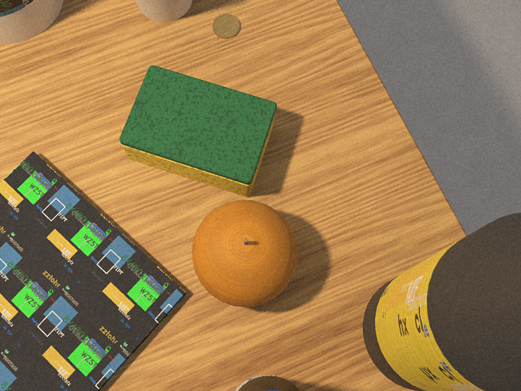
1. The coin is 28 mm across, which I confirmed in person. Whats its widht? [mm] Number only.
28
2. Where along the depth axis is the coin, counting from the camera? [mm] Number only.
671
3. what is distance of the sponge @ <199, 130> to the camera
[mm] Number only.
581
